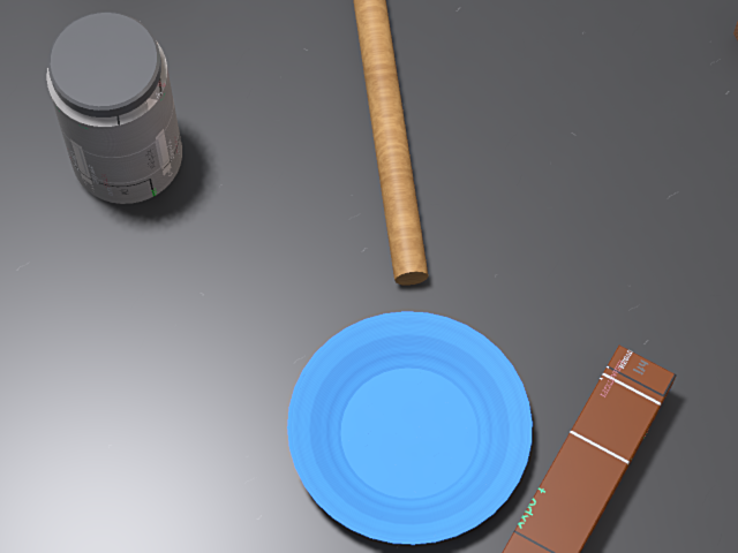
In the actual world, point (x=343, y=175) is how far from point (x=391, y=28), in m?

I'd say 0.13 m.

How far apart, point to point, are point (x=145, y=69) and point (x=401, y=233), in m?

Approximately 0.23 m.

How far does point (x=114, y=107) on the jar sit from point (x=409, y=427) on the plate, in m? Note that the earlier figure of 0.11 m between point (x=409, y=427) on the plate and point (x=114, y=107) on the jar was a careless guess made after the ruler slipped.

Roughly 0.31 m.

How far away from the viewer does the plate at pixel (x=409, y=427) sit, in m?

The camera is 1.42 m from the plate at pixel (x=409, y=427).

